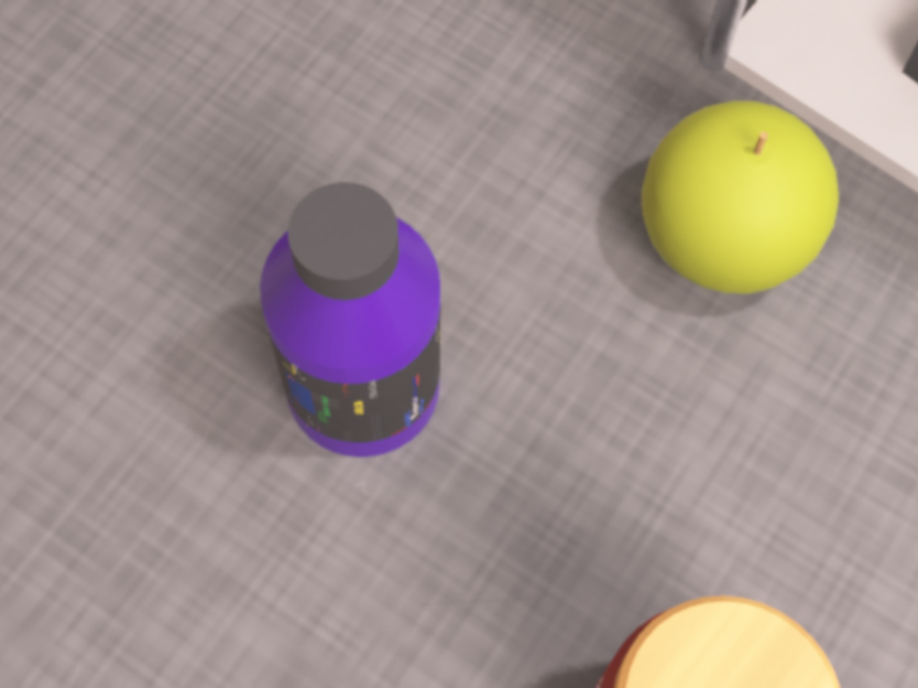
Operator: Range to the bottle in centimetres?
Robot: approximately 39.5 centimeters
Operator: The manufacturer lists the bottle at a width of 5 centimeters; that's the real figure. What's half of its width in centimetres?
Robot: 2.5 centimeters
